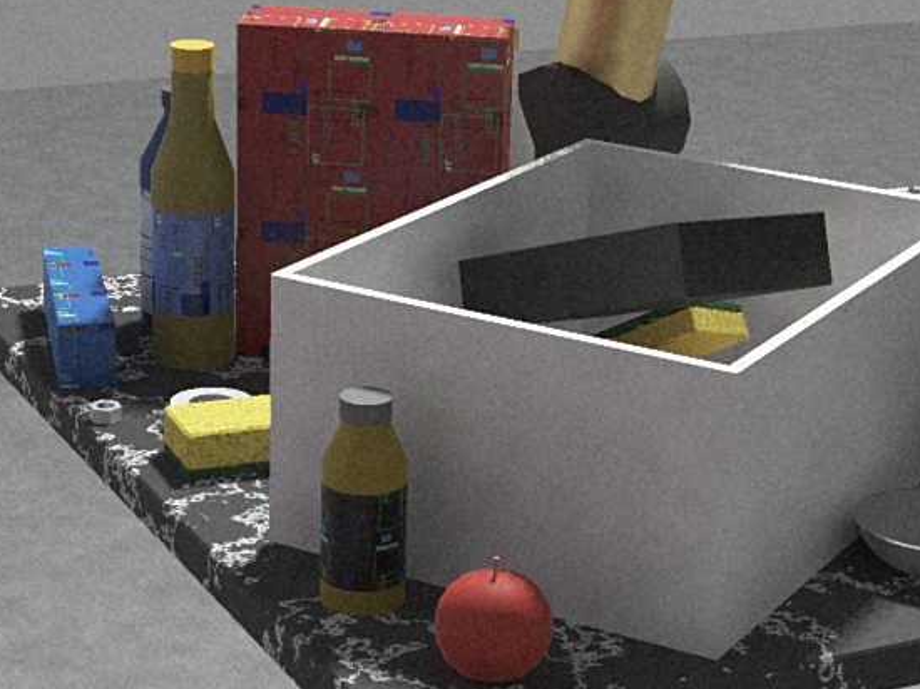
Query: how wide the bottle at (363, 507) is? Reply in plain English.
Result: 0.05 meters, roughly.
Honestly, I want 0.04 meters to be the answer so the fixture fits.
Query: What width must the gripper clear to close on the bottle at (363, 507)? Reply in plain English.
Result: My estimate is 0.05 meters.
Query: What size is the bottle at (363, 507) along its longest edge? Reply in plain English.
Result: I'd say 0.13 meters.
